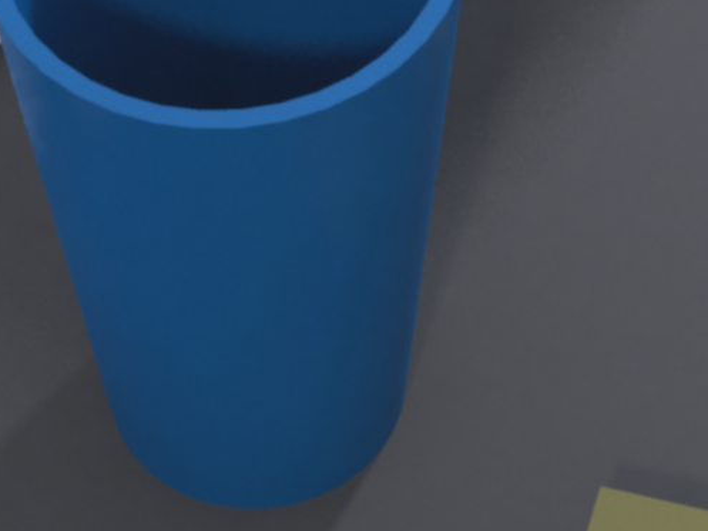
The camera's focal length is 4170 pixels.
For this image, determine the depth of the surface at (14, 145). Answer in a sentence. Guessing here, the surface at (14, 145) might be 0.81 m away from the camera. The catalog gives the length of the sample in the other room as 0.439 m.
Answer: The distance from the camera to the surface at (14, 145) is 0.686 m.
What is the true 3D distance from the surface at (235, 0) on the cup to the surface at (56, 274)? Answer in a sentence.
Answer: A straight line from the surface at (235, 0) on the cup to the surface at (56, 274) would be 0.071 m long.
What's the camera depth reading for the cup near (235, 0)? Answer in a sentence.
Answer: The cup near (235, 0) is at a depth of 0.621 m.
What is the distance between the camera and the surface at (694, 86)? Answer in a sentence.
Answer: Measured from the camera, the surface at (694, 86) is 0.69 m away.
